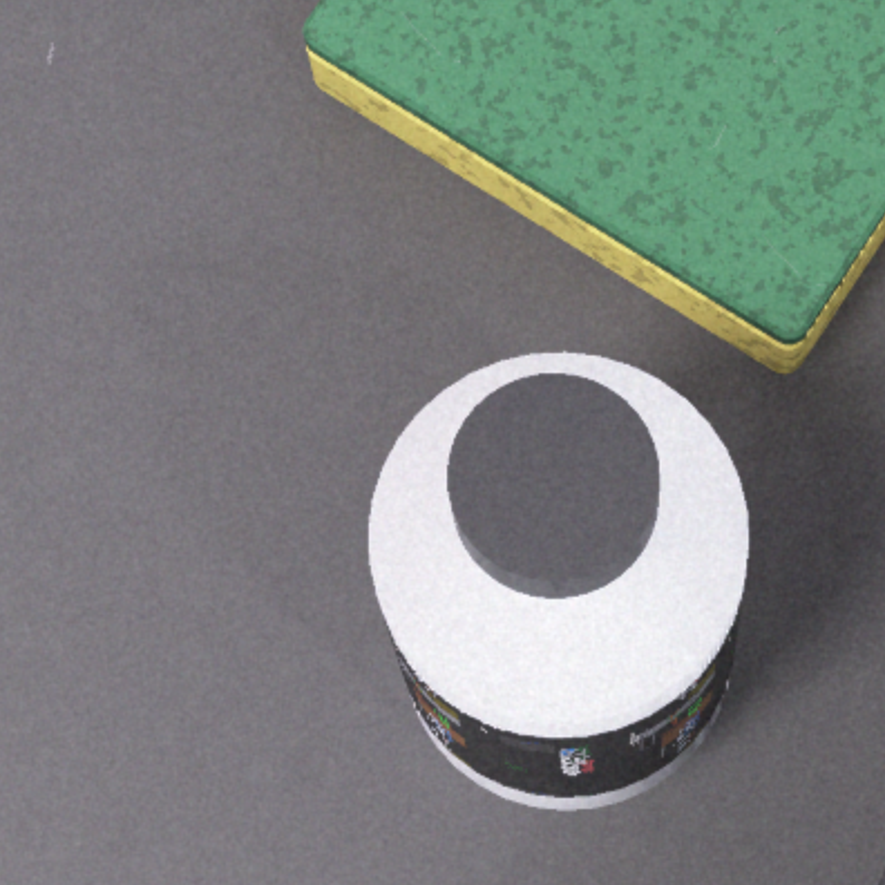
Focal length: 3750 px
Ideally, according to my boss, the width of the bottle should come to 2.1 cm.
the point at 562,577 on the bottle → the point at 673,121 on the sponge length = 14.5 cm
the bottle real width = 5.5 cm
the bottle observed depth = 52.3 cm
